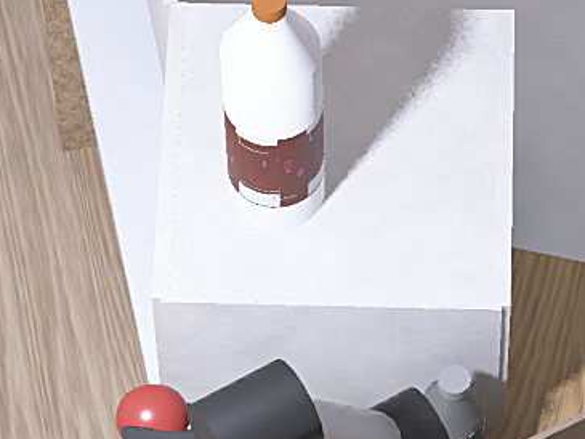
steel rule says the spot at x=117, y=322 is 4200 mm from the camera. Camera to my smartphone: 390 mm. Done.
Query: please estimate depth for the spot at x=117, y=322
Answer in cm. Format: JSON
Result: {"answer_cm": 420}
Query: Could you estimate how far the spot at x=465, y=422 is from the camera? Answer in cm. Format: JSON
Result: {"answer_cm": 341}
